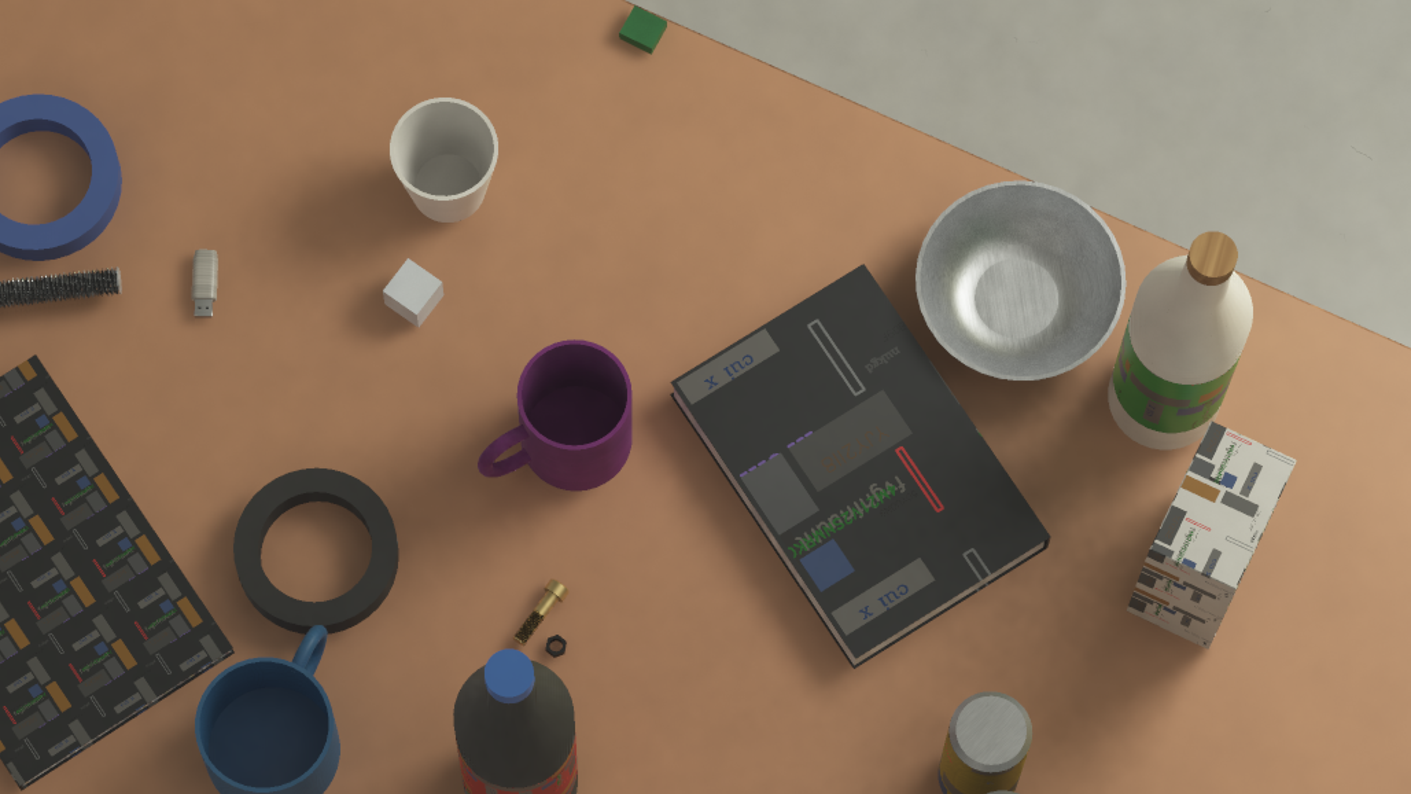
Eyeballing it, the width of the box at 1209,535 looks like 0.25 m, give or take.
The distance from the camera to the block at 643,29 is 3.42 m.
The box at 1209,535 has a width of 0.06 m.
